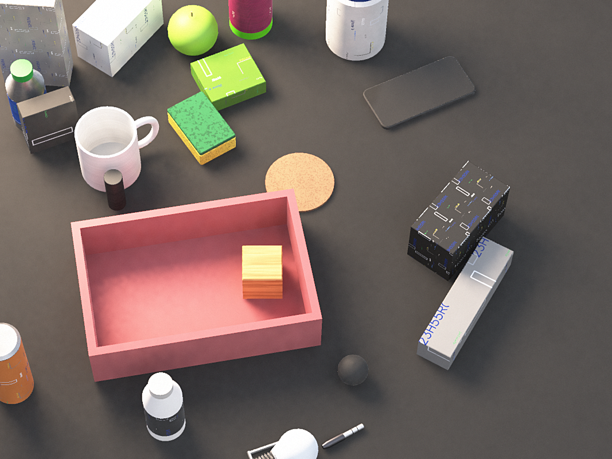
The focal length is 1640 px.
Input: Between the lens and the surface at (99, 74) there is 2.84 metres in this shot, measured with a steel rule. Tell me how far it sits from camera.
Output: 2.84 metres.
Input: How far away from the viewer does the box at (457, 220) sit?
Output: The camera is 2.6 metres from the box at (457, 220).
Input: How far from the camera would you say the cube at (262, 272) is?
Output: That's 2.57 metres.
